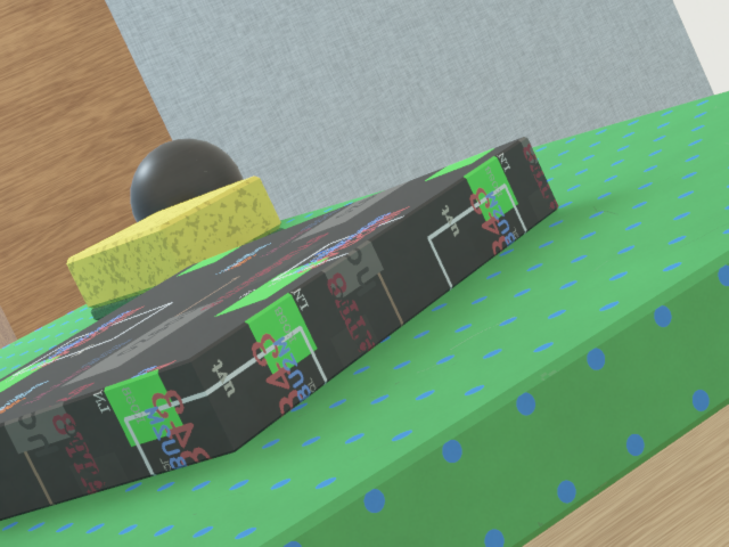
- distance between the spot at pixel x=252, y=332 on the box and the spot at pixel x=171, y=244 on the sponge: 15.2 in.
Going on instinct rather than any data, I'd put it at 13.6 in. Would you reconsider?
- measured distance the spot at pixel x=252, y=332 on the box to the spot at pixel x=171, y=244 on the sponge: 15.2 in.
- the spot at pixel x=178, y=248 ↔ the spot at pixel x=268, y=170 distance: 130 in.
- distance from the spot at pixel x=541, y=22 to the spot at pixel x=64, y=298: 121.6 in.
